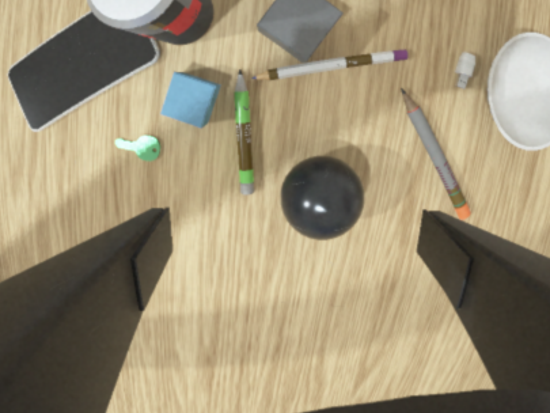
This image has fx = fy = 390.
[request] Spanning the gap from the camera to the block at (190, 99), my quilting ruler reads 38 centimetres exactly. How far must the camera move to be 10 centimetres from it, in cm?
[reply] 28
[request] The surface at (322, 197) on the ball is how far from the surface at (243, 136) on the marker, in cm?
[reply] 11.6
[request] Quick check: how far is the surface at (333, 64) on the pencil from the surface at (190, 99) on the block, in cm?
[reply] 15.7
